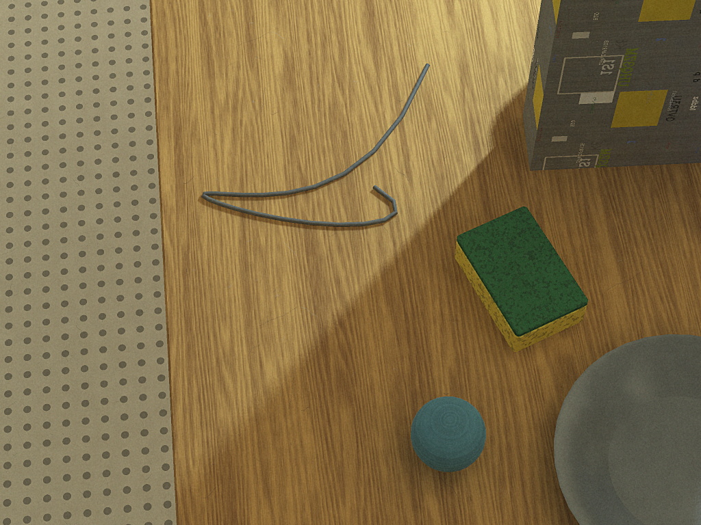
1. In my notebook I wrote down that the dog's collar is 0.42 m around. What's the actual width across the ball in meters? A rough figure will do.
0.06 m.
